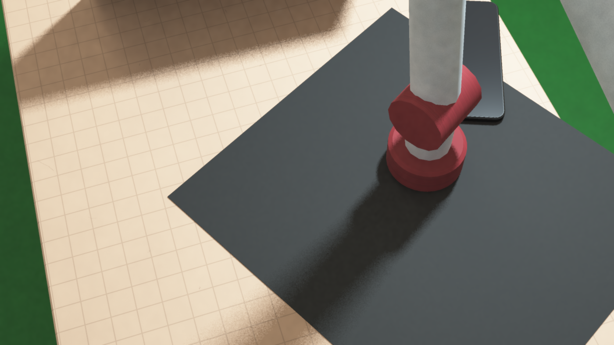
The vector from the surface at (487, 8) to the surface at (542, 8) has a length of 1229mm.
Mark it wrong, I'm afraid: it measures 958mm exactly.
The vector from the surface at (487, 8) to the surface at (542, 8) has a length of 958mm.
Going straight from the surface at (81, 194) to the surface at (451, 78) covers 292mm.
